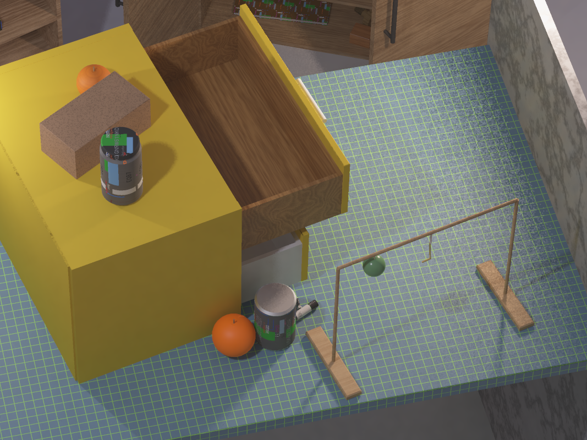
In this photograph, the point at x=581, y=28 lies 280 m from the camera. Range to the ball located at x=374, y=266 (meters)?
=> 4.82 m from the camera.
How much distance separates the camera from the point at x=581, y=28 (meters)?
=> It looks closer to 6.83 m, so I'd double-check that 280 m.
